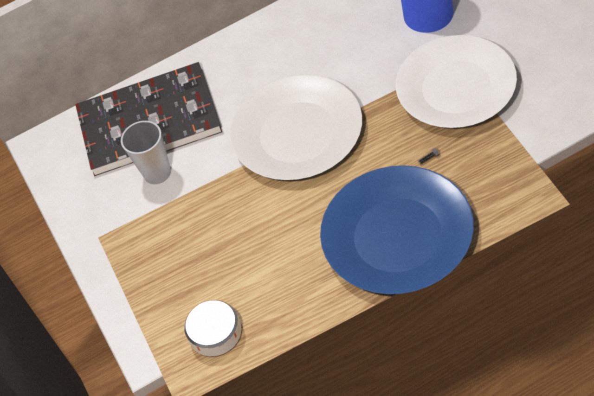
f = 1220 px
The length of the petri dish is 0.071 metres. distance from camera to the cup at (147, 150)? About 2.02 metres
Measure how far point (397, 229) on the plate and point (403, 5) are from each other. About 0.45 metres
